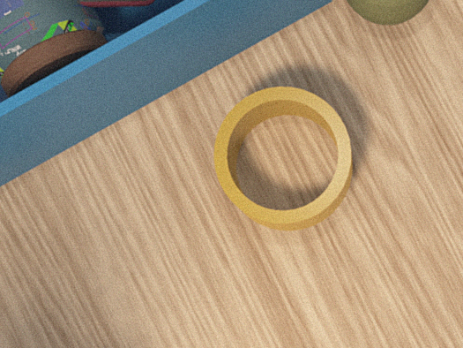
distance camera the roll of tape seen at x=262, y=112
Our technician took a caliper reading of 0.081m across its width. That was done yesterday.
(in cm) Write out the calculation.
Real span = 8.1 cm (from the question)
Edges: (234, 107), (336, 208)
Apparent span = sqrt((336 - 234)**2 + (208 - 107)**2) = 144 px
Focal length ~ 990 px
Distance from the camera = focal length * real span / apparent span = 990 * 8.1 / 144 = 55.7 cm
